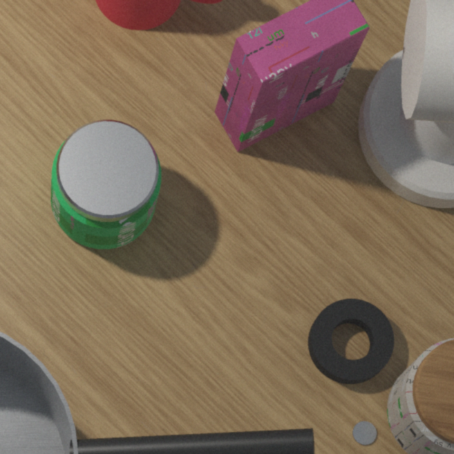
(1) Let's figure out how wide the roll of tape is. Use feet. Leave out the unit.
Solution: 0.2
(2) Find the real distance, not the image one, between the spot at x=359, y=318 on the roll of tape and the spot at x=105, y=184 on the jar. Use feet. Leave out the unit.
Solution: 0.7
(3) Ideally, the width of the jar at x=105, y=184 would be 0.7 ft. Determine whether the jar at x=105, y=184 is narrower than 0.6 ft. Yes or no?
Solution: Yes
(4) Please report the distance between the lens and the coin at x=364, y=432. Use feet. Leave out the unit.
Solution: 5.3
